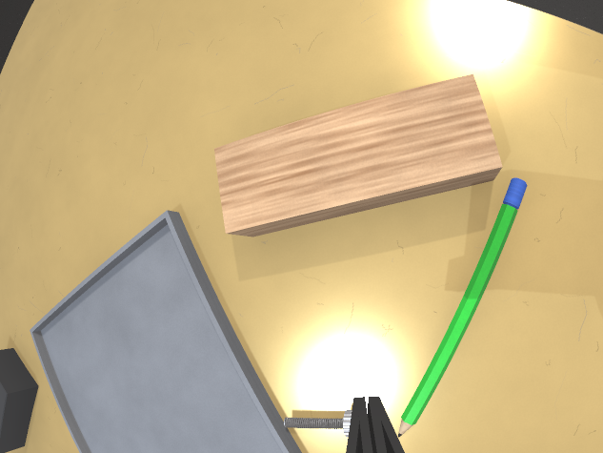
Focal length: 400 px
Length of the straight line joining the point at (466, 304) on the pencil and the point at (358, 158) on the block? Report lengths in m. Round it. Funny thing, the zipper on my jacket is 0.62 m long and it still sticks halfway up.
0.08

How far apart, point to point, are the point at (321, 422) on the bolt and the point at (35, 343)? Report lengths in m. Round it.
0.24

